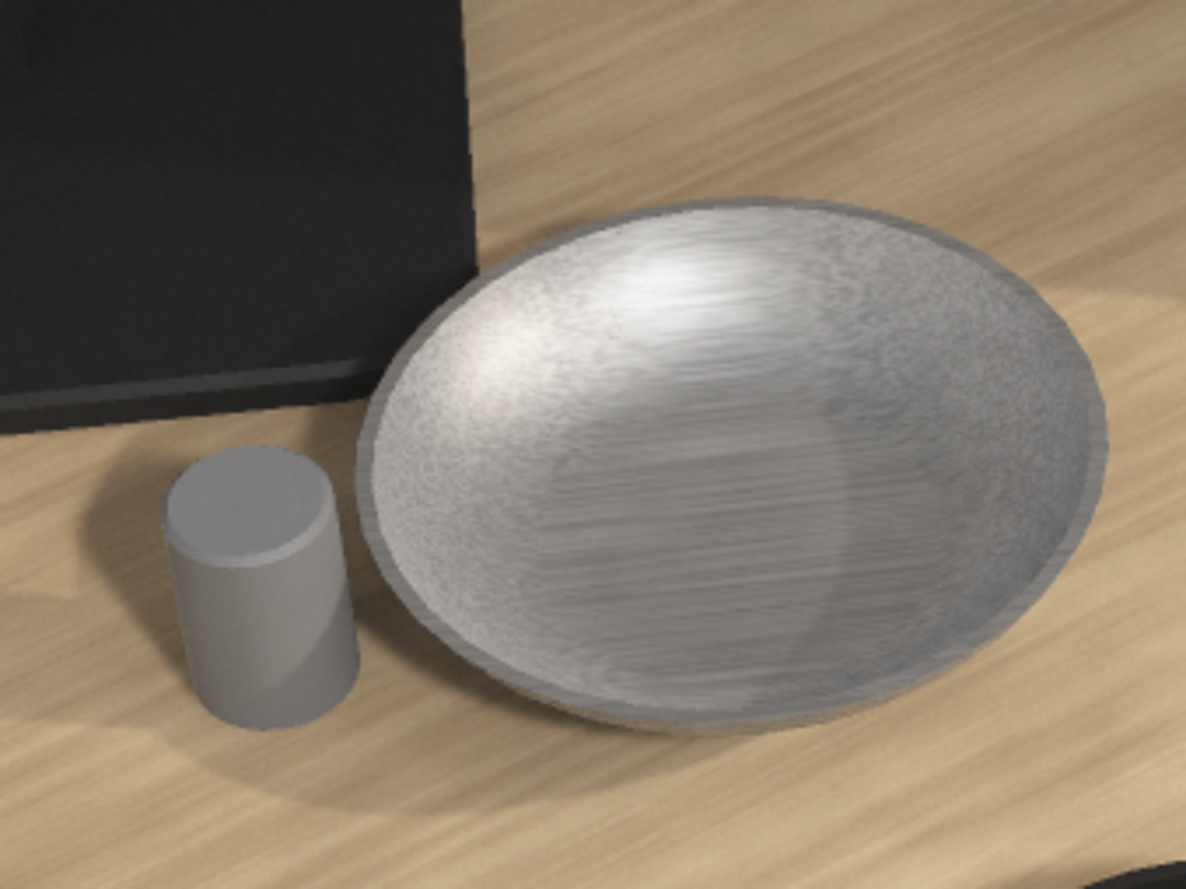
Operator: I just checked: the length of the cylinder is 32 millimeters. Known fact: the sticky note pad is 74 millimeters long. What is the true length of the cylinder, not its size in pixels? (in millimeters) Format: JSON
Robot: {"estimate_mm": 32}
